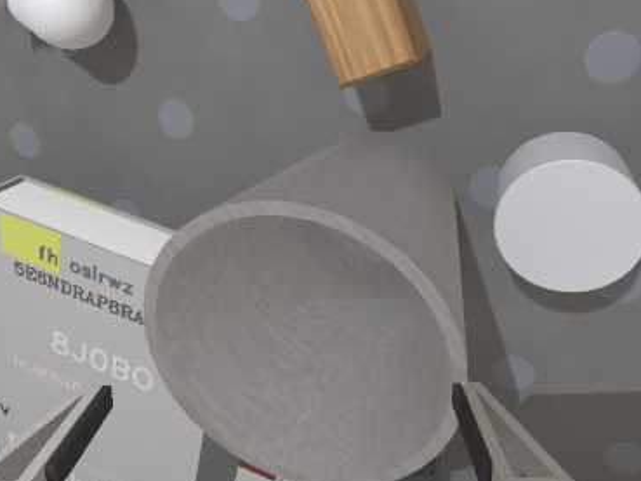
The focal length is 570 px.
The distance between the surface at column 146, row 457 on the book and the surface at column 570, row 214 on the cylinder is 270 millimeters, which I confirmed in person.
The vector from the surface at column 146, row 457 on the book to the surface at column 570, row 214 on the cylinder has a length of 270 millimeters.
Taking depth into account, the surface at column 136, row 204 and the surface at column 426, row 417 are 201 millimeters apart.
